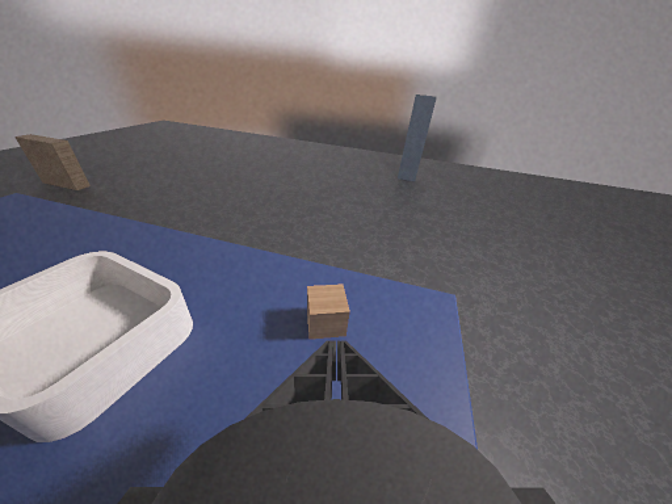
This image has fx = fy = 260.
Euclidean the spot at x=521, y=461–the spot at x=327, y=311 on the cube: 124.7 cm.
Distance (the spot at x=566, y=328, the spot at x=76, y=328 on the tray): 204.4 cm.
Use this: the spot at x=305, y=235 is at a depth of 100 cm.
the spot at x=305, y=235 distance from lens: 100 cm.
